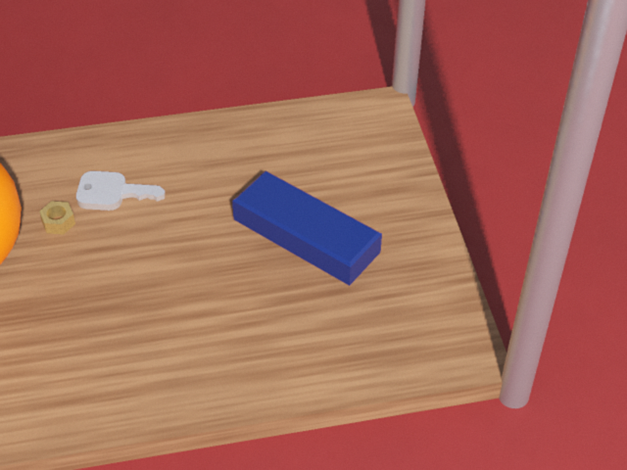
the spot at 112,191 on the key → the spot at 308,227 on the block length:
9.2 centimetres
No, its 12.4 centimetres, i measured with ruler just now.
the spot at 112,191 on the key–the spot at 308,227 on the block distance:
12.4 centimetres
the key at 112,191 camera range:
69.4 centimetres
